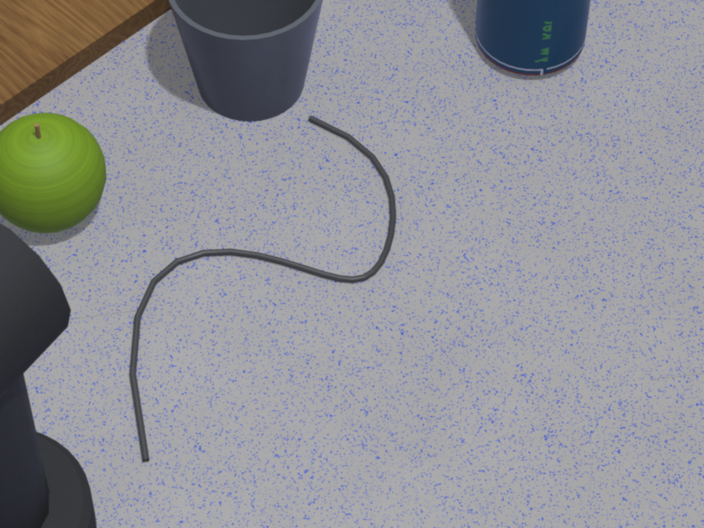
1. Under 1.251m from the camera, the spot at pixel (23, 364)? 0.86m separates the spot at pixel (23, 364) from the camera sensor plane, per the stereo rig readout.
yes
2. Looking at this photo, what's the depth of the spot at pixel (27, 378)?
1.057m
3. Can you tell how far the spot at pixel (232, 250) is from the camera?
1.101m
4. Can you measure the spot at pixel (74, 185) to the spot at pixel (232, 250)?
0.089m
